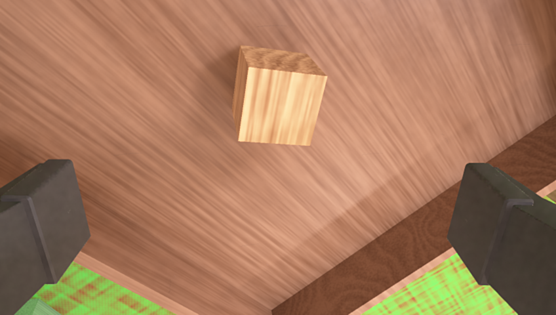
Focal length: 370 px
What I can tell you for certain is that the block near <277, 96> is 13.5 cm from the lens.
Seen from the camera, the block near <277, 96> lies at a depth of 13.5 cm.
